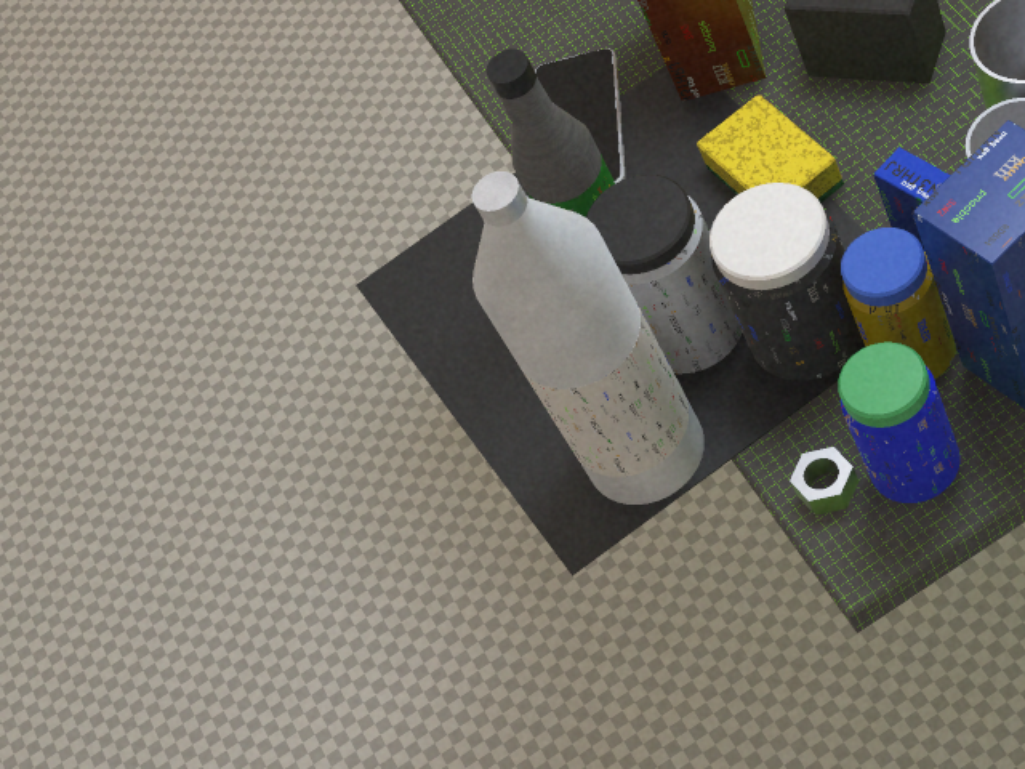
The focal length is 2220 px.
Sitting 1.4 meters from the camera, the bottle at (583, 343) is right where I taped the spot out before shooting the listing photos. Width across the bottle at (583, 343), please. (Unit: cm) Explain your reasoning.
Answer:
Distance from the camera: about 140.0 cm (from the question)
Opposite edges: (523, 369), (634, 299)
Span in pixels = sqrt((634 - 523)^2 + (369 - 299)^2) = 131 px
Physical span = distance from the camera * span in pixels / focal length = 140.0 * 131 / 2220 = 8.3 cm
